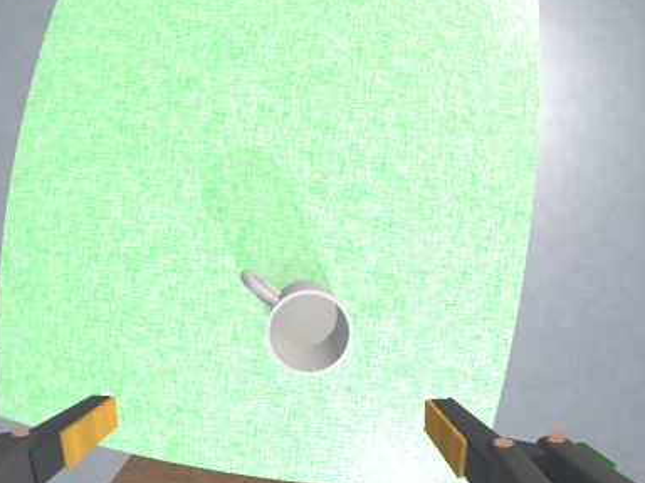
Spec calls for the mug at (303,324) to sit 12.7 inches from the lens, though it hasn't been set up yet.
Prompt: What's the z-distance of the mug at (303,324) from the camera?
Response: Approx. 16.3 inches

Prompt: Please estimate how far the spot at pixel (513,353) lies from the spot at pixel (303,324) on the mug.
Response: Approx. 47.2 inches

